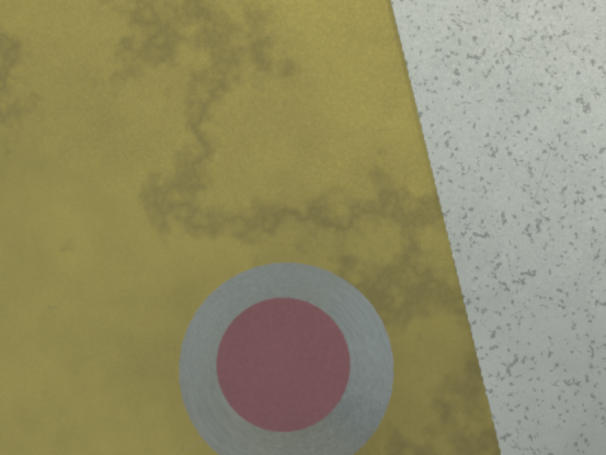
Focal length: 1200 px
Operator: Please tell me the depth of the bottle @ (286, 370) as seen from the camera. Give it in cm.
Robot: 26.8 centimeters
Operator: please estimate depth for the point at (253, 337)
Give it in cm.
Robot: 26.9 centimeters
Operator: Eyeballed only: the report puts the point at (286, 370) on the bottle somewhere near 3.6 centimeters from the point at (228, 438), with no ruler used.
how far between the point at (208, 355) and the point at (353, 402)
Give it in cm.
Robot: 3.7 centimeters
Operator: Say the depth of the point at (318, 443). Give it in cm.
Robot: 29.3 centimeters
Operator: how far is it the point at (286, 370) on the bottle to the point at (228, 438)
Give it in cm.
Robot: 3.9 centimeters
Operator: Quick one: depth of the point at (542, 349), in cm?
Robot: 40.5 centimeters
